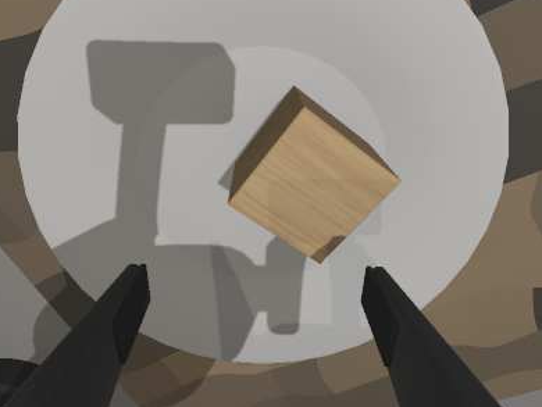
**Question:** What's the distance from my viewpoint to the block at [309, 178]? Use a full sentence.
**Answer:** The depth of the block at [309, 178] is 14.1 cm.

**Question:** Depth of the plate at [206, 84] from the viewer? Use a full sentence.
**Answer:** Relative to the camera, the plate at [206, 84] sits at a depth of 17 cm.

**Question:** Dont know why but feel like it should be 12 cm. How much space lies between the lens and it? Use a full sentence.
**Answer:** Measured from the camera, the plate at [206, 84] is 17 cm away.

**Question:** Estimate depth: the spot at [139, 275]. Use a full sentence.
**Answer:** The camera is separated from the spot at [139, 275] by 11.3 cm.

